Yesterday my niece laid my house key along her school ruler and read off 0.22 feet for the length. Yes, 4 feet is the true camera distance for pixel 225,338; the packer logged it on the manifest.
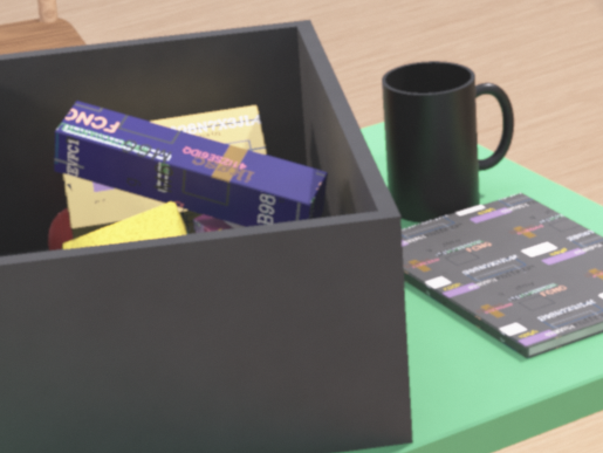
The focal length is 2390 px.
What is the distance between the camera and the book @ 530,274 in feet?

5 feet.

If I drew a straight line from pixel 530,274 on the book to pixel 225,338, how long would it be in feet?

1 foot.

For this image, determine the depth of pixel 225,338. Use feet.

4 feet.

